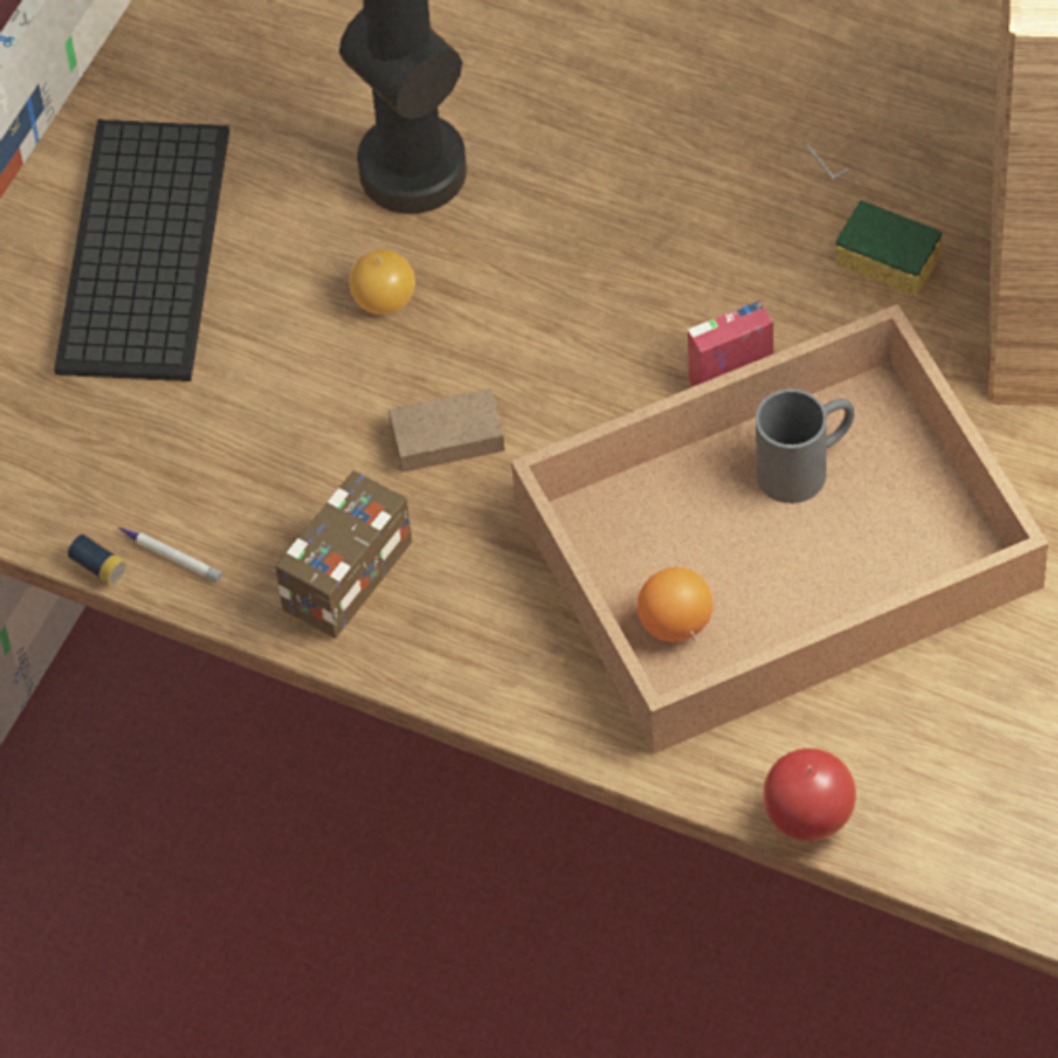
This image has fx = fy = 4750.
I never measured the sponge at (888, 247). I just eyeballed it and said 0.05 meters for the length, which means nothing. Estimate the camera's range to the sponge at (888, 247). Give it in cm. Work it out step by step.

Real size: about 9.5 cm
Edge pixels: (843, 230), (934, 265)
Apparent size = sqrt((934 - 843)^2 + (265 - 230)^2) = 97 px
Distance = focal length * real size / apparent size = 4750 * 9.5 / 97 = 465.2 cm
